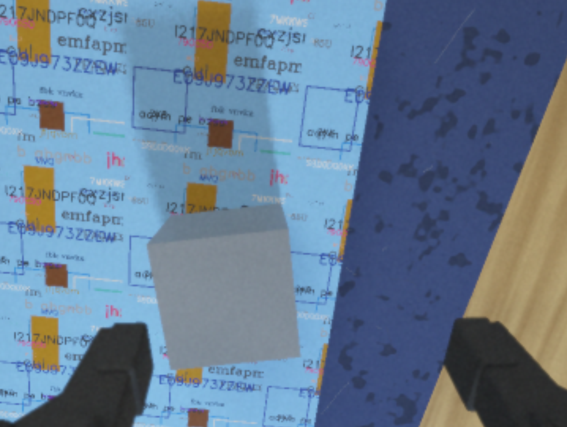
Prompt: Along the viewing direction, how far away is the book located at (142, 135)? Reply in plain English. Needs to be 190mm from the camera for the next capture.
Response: I'd say 162mm.

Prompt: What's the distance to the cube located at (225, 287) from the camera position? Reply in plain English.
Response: The cube located at (225, 287) sits about 133mm away.

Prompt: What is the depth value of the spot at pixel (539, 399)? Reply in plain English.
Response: Looks like 82mm.

